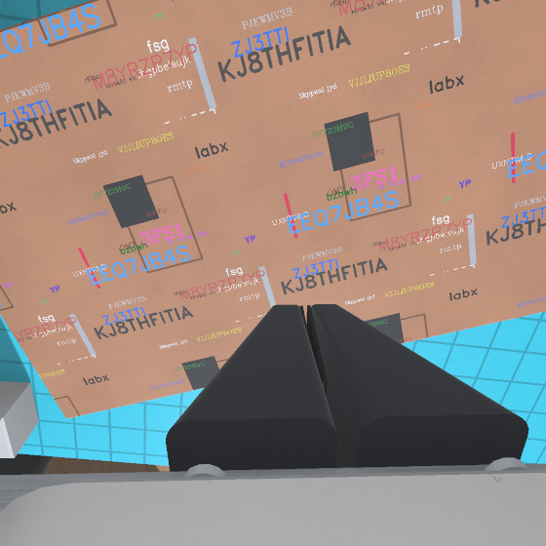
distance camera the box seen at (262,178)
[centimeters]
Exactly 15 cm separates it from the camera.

15 cm

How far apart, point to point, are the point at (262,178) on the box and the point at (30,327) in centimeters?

around 11.6 cm

